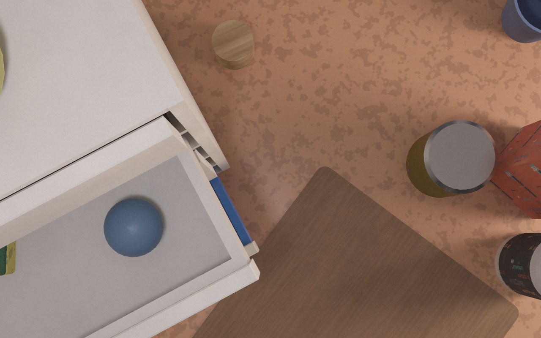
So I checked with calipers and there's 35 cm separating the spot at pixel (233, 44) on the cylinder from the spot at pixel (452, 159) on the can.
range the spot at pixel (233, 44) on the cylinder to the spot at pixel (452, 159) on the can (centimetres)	35
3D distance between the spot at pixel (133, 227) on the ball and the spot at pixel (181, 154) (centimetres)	8.5
